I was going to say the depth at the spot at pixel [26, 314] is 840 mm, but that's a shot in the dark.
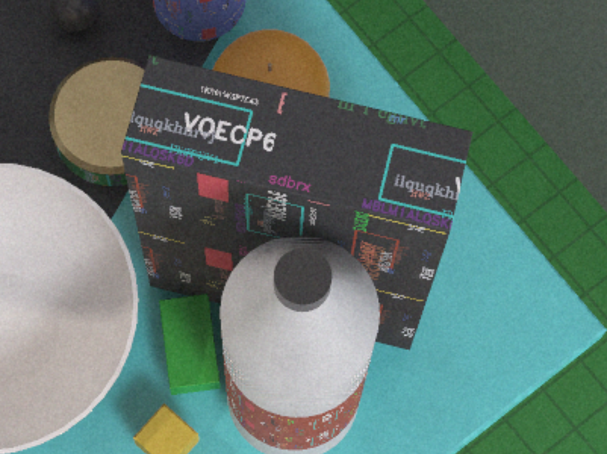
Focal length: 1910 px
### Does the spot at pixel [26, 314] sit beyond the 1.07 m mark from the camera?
yes

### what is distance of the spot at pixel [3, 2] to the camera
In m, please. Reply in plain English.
The camera sees the spot at pixel [3, 2] at a depth of 1.36 m.

